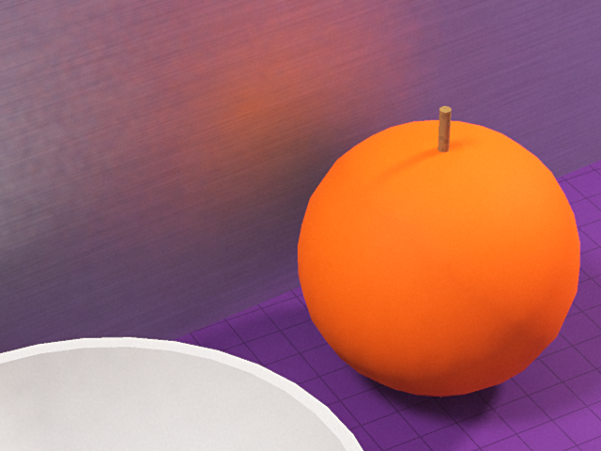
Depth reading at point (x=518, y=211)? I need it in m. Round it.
~0.39 meters.

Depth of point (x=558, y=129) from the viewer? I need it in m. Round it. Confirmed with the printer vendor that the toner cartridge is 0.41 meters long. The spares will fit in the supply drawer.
~0.49 meters.

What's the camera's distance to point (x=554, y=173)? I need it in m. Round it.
~0.49 meters.

